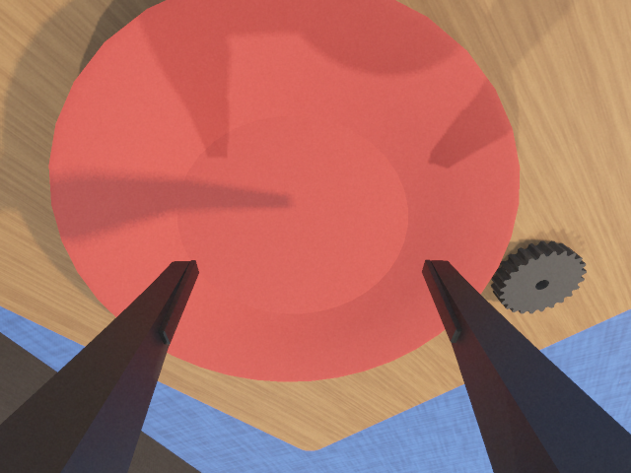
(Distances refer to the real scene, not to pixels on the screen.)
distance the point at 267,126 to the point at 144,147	5.5 cm
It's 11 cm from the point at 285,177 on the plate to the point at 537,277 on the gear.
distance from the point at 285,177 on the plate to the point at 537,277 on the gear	11 cm
